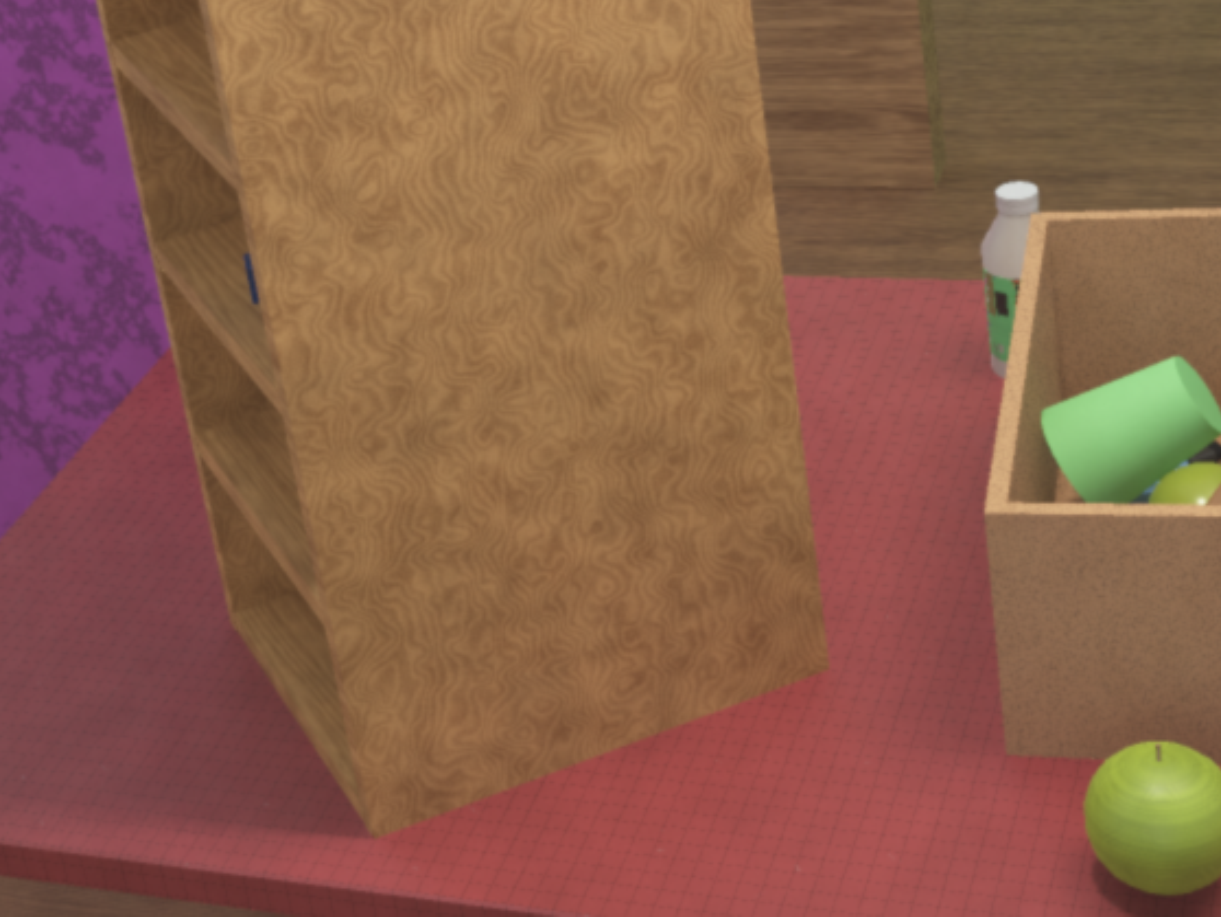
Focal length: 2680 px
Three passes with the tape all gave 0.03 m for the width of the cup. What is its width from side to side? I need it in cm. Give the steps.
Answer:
Actual size ~ 3.0 cm (as stated)
So the width is 3.0 cm.
